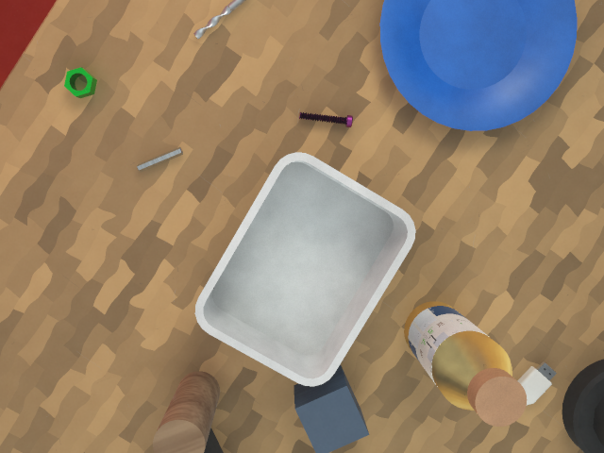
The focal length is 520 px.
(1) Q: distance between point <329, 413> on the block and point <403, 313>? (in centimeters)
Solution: Approximately 10 centimeters
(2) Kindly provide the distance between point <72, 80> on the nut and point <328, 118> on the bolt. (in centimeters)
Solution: Approximately 19.6 centimeters
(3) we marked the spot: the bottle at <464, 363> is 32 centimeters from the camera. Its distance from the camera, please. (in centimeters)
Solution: 32 centimeters
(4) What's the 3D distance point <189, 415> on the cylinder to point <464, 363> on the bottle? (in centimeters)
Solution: Approximately 18.2 centimeters
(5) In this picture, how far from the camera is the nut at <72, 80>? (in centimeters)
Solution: Approximately 39.2 centimeters
